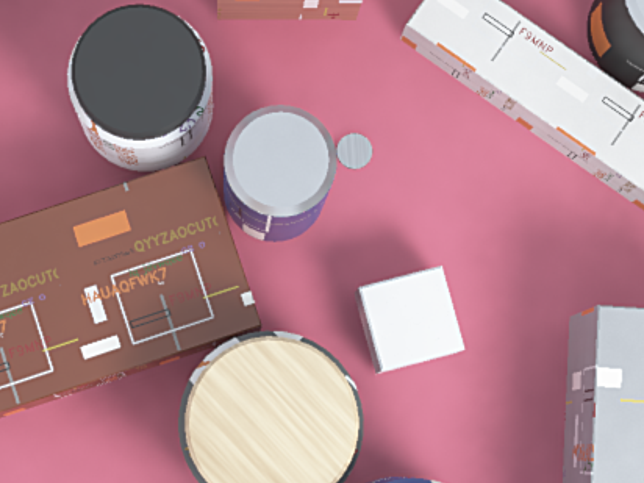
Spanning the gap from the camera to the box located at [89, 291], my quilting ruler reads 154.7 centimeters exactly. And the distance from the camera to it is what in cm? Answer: 154.7 centimeters
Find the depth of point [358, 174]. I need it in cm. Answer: 164.1 centimeters
